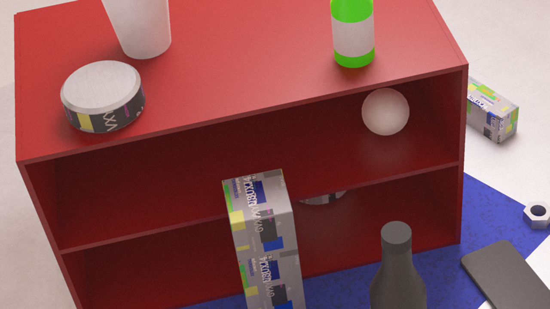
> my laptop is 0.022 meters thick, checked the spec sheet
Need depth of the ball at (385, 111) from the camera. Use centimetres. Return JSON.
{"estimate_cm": 111.7}
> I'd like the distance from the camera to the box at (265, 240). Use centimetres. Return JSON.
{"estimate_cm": 103.3}
